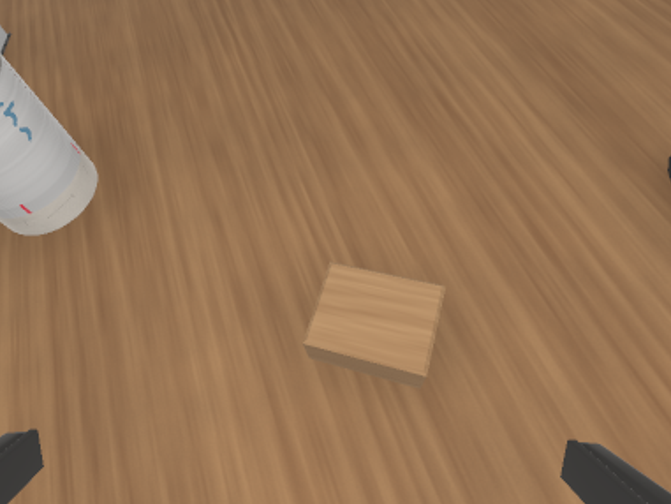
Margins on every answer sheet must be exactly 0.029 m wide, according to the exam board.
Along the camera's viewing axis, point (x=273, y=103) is 0.233 m out.
